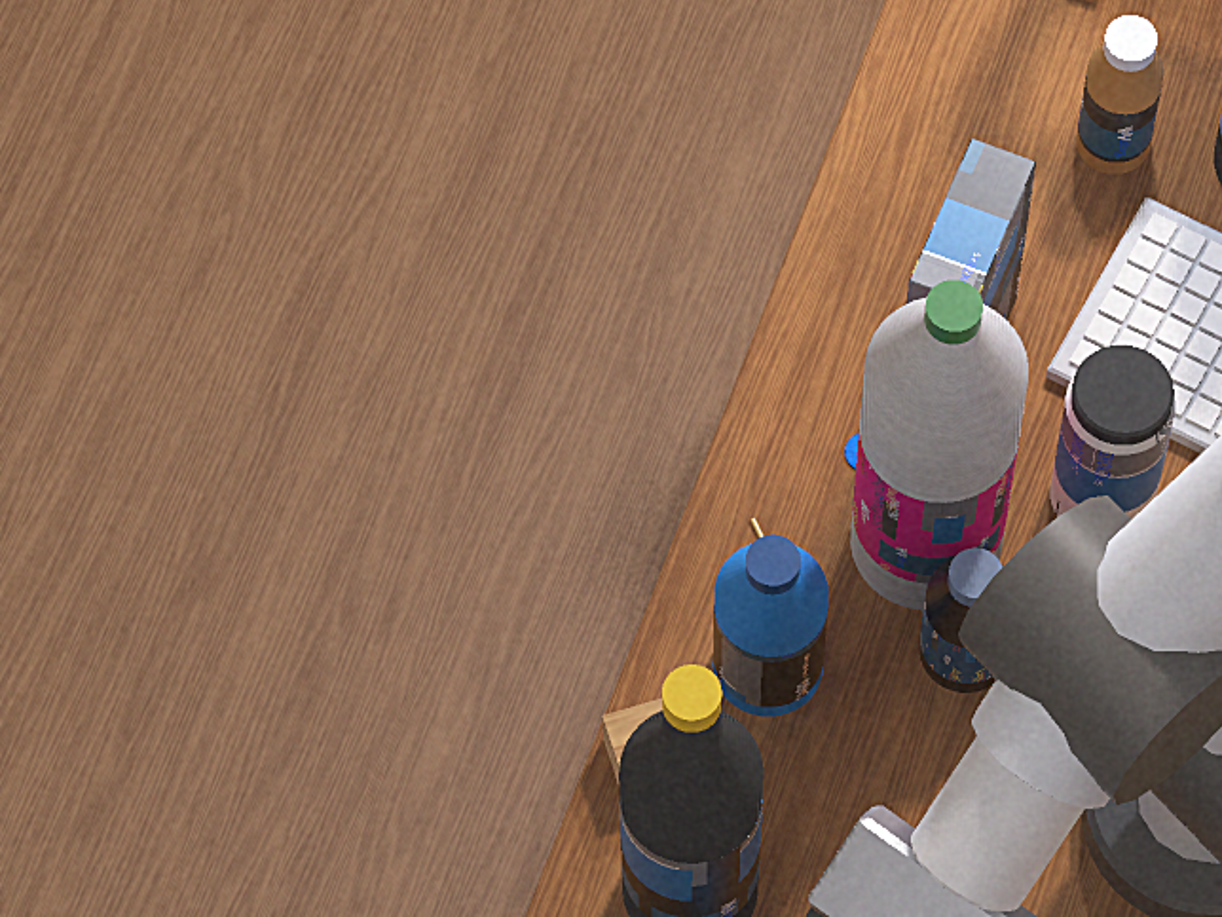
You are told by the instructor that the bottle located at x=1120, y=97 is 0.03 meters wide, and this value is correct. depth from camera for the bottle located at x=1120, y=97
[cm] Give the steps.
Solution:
Actual size = 3.0 cm (as stated)
Edge pixels: (1083, 87), (1158, 101)
Apparent size = sqrt((1158 - 1083)^2 + (101 - 87)^2) = 76 px
Focal length ≈ 4840 px
Depth = focal length * actual size / apparent size = 4840 * 3.0 / 76 = 191.1 cm
